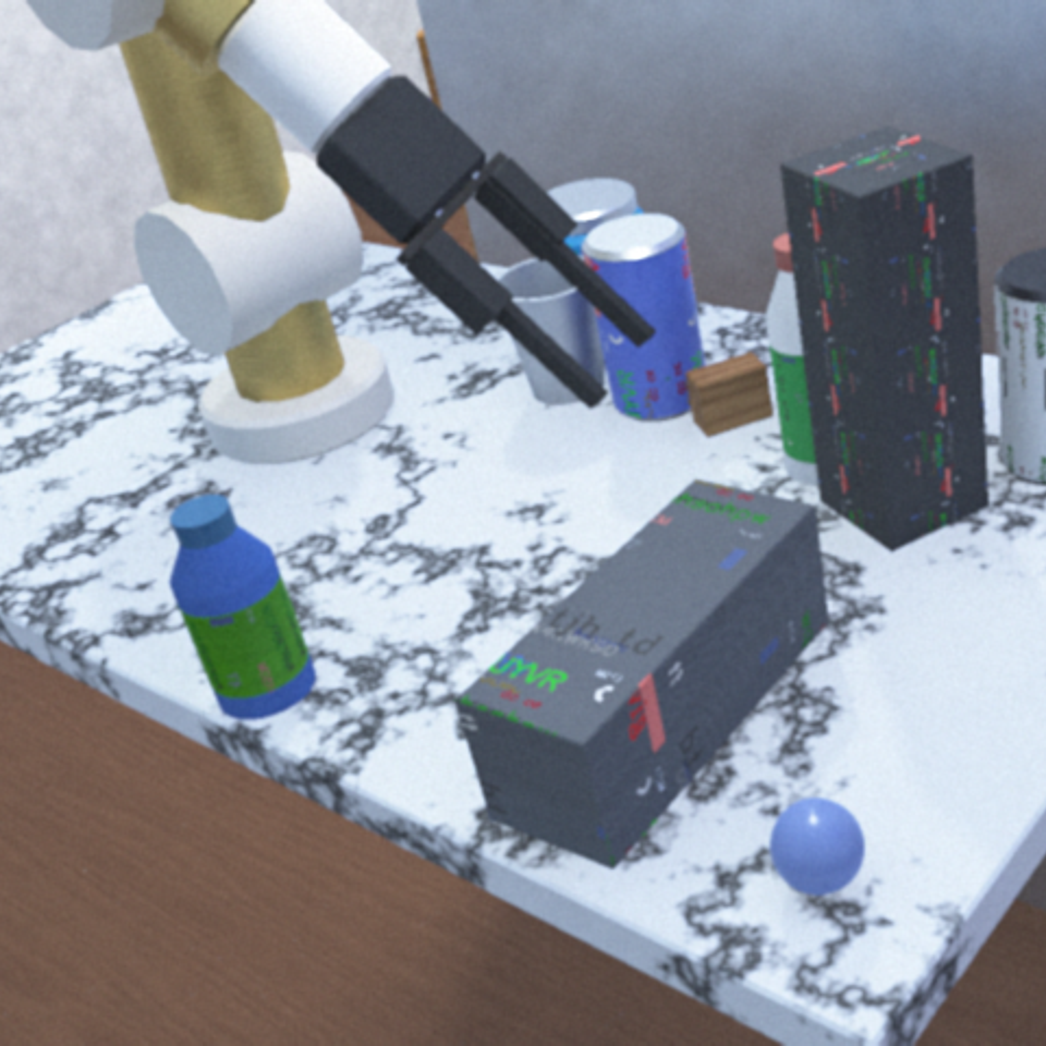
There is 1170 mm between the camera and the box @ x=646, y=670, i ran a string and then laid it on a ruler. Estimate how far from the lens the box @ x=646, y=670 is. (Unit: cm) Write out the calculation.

Distance from the camera = 117.0 cm (given)
There's nothing to calculate: the depth is 117.0 cm.
